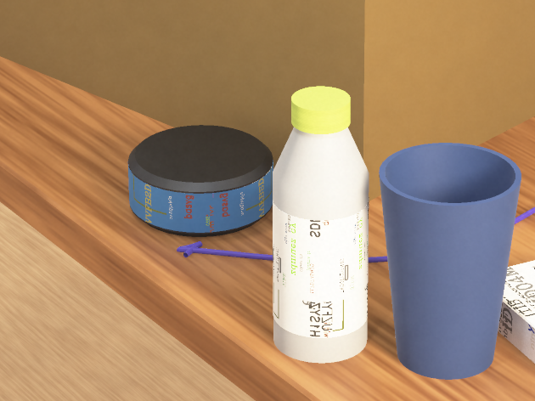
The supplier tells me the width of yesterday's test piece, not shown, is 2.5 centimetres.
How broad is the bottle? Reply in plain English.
The width of the bottle is 4.9 centimetres.
